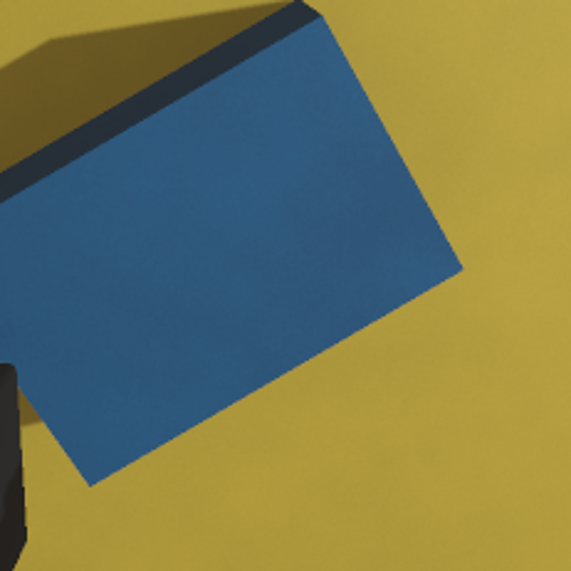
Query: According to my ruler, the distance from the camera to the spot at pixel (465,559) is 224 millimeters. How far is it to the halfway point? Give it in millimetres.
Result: 112 millimeters
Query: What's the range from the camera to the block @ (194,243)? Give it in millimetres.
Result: 169 millimeters
